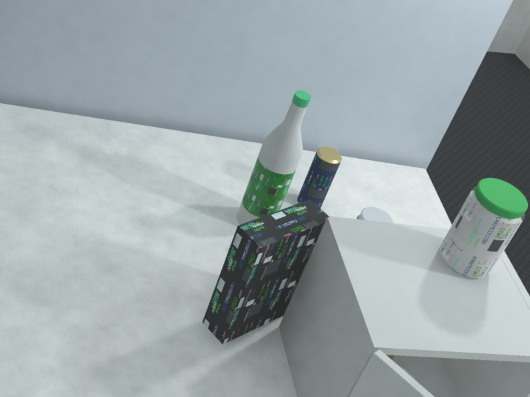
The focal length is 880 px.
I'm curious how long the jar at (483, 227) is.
approximately 0.16 m
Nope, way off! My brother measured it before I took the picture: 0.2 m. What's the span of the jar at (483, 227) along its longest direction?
0.2 m
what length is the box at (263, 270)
approximately 0.32 m
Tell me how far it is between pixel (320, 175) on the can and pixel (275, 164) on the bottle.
approximately 0.22 m
